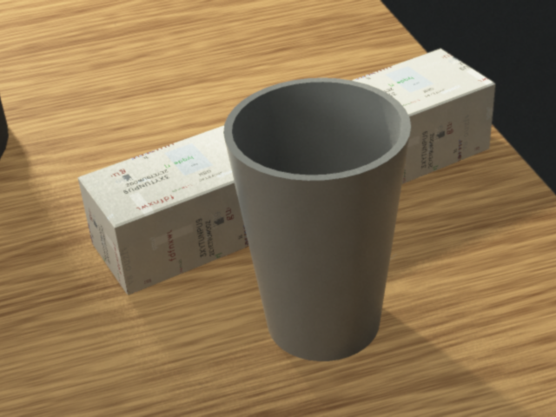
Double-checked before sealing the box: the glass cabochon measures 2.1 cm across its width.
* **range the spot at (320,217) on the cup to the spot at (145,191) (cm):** 10.9
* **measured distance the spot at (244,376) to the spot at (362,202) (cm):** 9.3
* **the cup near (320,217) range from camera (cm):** 33.6
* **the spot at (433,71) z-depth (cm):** 48.4
